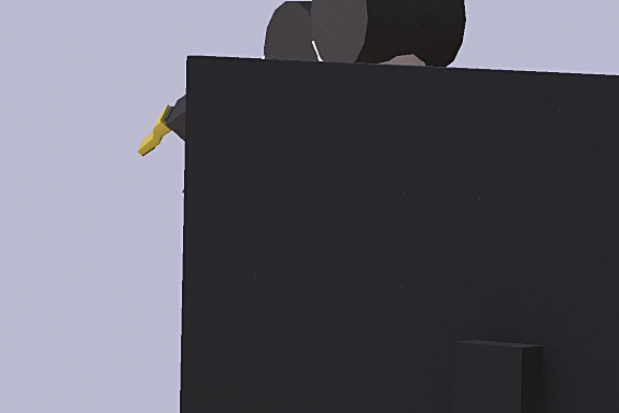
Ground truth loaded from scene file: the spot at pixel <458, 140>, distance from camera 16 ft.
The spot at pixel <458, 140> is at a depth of 16 ft.
